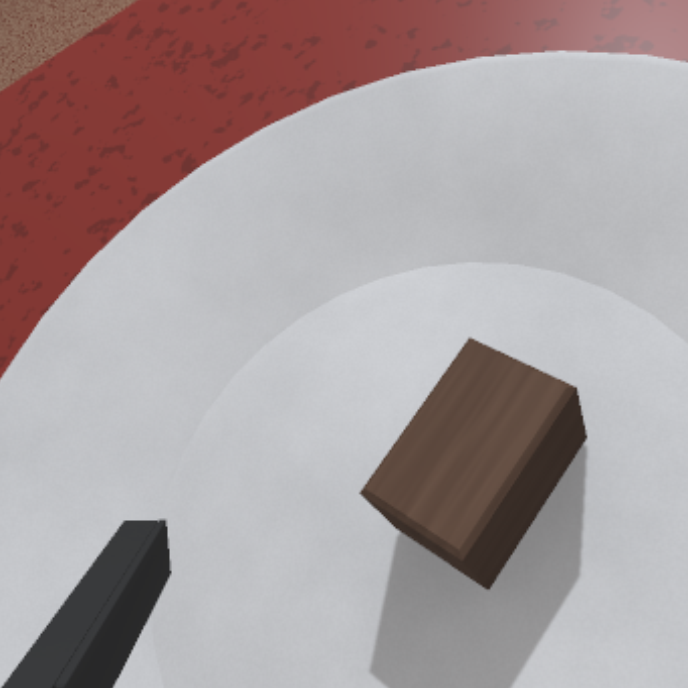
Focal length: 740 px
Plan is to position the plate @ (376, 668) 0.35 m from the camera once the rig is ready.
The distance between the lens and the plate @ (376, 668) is 0.155 m.
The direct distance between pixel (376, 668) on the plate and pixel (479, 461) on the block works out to 0.053 m.
